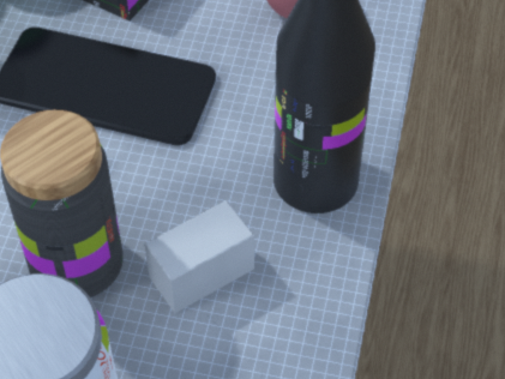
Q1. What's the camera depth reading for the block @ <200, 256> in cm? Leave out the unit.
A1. 72.5

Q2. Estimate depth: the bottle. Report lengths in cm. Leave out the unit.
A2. 67.7

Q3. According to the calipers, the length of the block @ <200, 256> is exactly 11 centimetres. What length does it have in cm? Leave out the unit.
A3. 11

